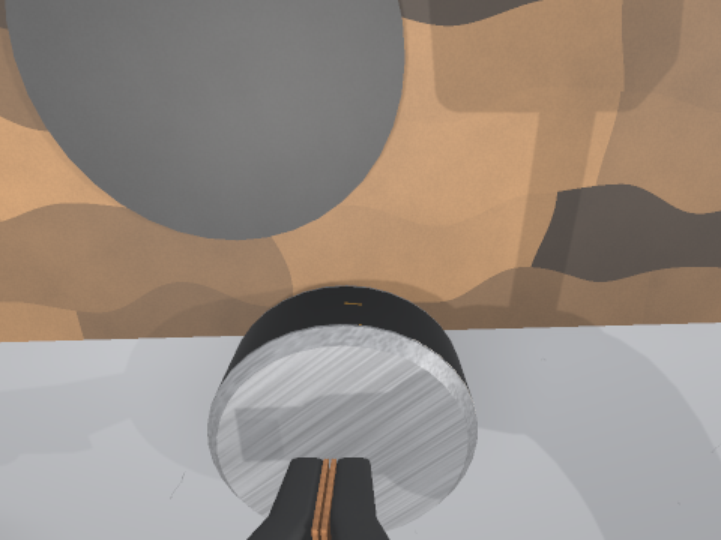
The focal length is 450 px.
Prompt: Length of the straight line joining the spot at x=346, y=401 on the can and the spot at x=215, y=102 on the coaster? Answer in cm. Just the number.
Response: 9.3

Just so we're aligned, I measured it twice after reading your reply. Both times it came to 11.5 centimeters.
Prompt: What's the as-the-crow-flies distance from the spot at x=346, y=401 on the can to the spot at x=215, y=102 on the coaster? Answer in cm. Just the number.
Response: 11.5

